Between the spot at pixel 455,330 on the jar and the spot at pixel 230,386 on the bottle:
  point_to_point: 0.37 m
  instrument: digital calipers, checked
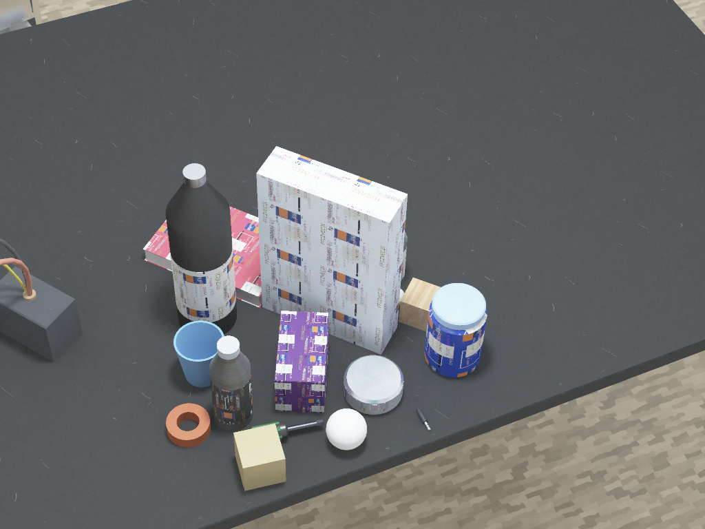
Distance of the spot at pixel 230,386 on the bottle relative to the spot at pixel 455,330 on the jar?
0.37 m
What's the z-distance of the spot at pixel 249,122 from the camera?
2.7 m
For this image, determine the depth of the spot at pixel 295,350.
2.24 m
